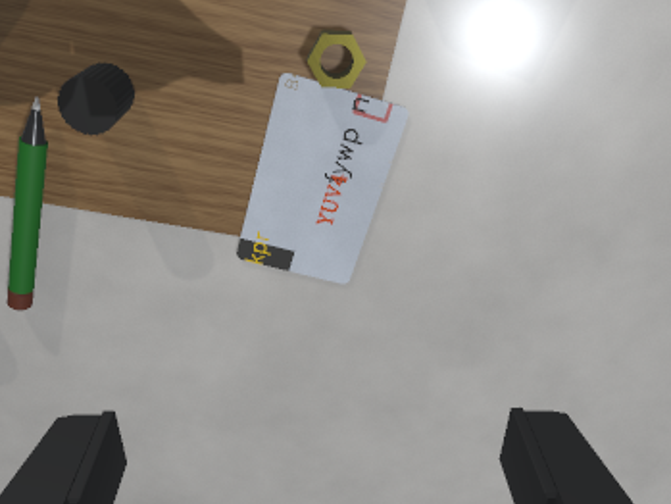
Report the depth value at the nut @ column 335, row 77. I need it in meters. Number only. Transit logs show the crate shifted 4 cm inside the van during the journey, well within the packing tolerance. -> 0.234
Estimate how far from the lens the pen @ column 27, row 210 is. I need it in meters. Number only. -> 0.252
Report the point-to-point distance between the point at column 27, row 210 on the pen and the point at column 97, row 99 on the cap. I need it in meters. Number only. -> 0.067
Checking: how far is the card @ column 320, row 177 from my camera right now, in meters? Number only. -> 0.261
